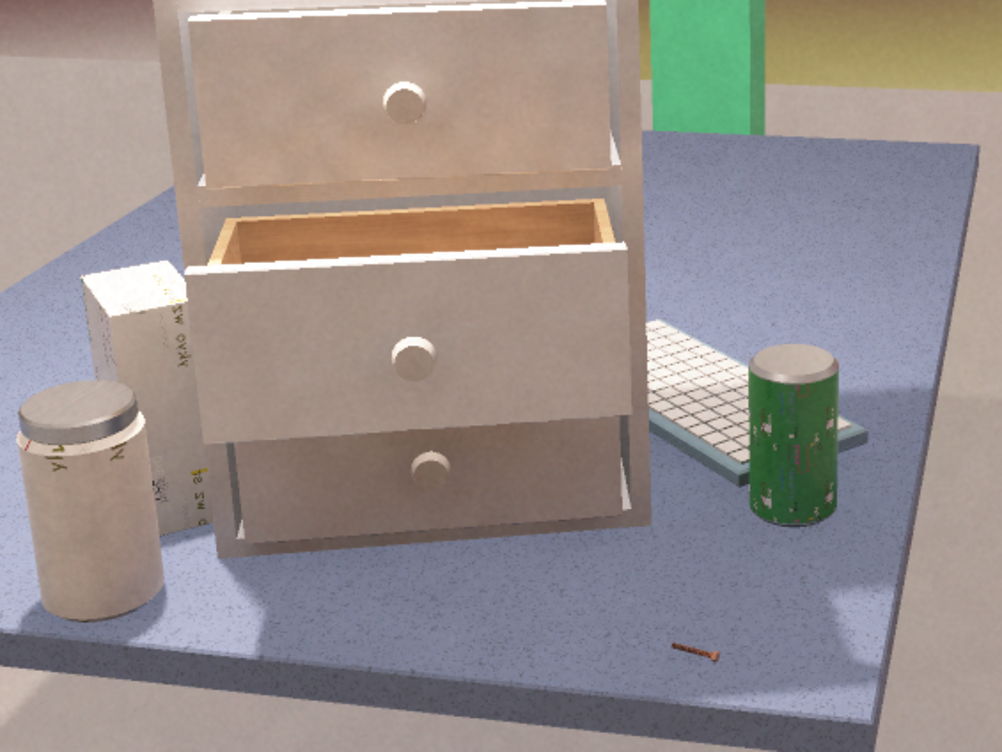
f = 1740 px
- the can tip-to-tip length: 132 millimeters.
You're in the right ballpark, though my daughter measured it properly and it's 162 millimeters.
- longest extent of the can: 162 millimeters.
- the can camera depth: 1535 millimeters.
